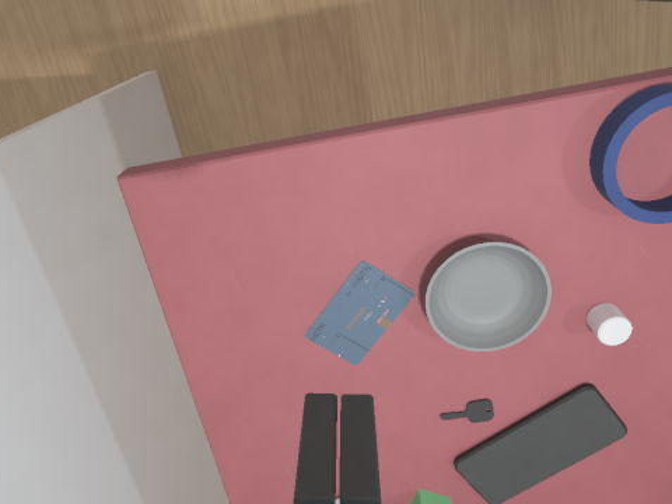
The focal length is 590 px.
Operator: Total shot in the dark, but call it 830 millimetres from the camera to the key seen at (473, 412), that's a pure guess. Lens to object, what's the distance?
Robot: 523 millimetres
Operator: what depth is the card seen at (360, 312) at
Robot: 484 millimetres
